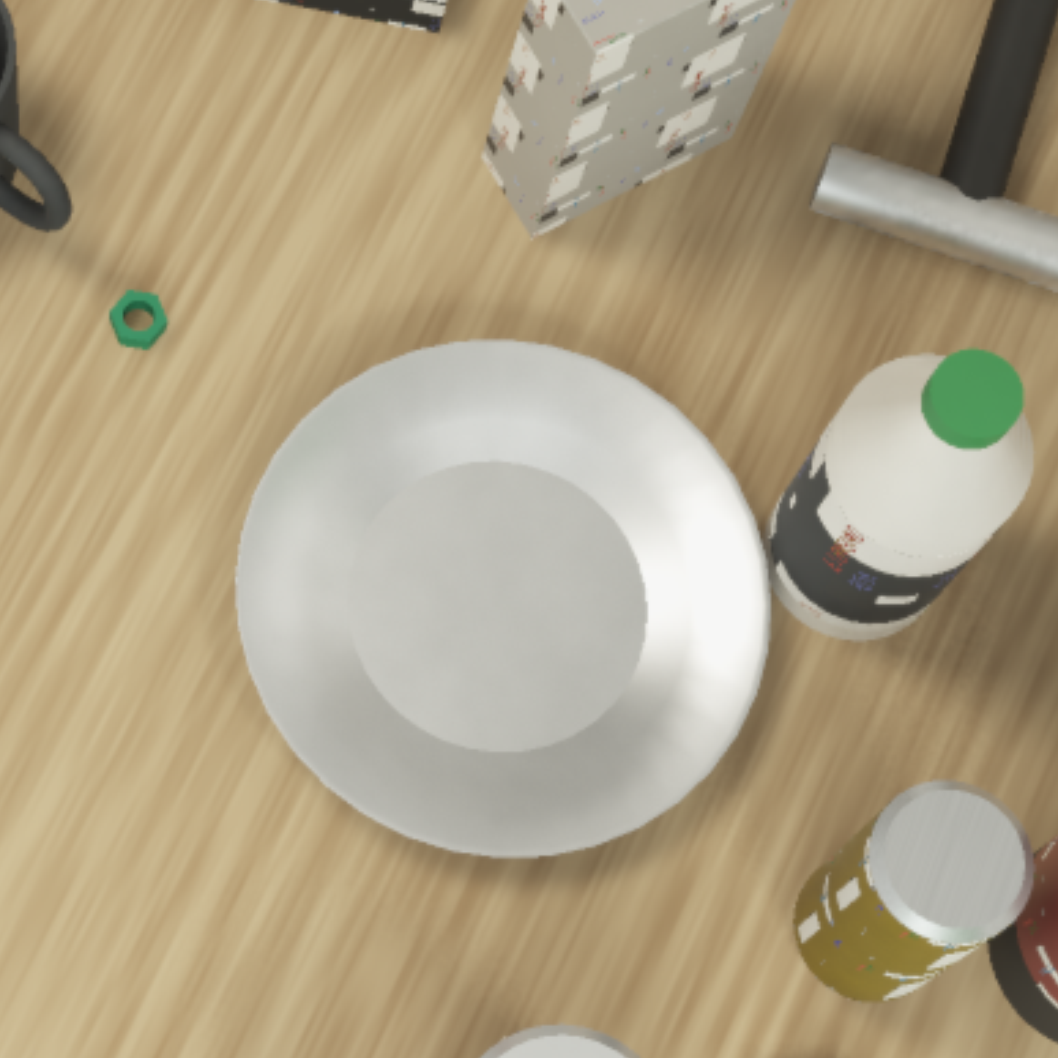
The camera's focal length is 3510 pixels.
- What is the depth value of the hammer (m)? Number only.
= 1.34
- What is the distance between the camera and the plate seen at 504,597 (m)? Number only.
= 1.29
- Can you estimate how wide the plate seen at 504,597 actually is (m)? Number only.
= 0.19
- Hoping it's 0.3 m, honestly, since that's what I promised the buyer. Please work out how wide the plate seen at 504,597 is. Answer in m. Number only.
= 0.19
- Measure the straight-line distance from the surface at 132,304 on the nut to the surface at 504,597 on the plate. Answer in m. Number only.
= 0.18
